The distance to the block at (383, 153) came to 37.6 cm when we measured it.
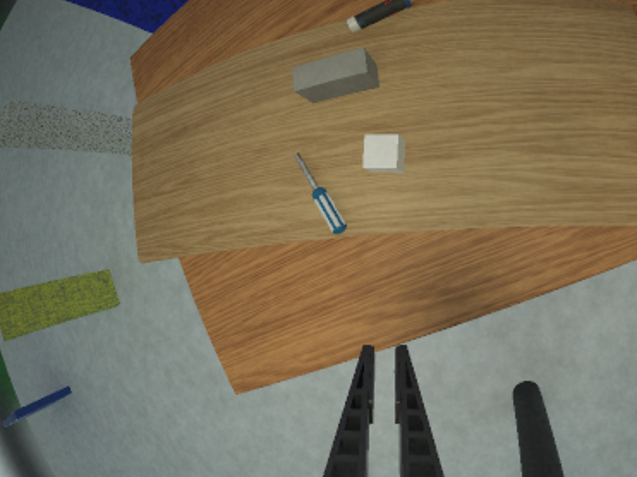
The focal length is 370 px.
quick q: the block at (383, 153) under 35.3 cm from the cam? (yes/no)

No

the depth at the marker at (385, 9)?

38.7 cm

